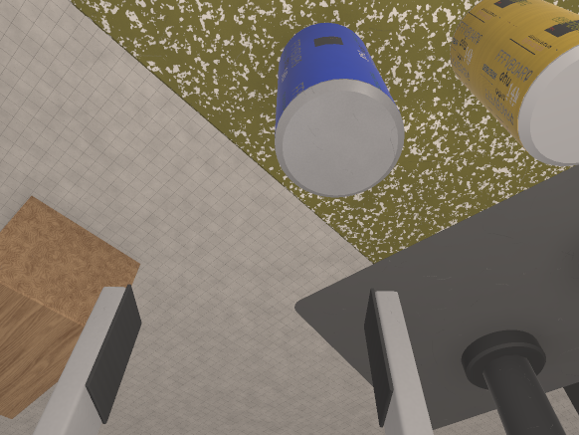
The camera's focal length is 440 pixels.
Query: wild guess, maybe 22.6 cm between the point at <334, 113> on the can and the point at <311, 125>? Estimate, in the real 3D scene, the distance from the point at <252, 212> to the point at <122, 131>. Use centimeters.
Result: It's about 46.1 cm.
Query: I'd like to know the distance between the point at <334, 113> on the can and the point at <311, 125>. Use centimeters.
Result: Roughly 1.2 cm.
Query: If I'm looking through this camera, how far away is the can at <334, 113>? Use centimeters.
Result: 20.9 cm from the camera.
